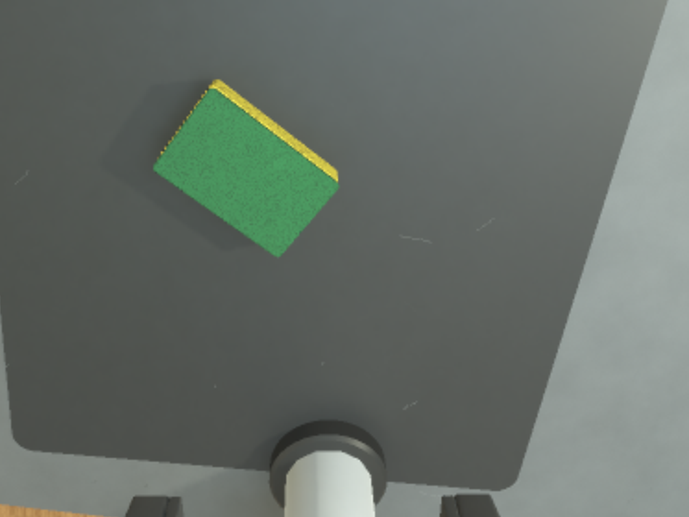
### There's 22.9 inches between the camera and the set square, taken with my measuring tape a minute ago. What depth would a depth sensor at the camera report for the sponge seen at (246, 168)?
16.4 inches

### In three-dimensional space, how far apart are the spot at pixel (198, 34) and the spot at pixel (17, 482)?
15 inches

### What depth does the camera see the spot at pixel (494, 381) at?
20.7 inches

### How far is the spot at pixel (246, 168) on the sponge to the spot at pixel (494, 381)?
9.6 inches

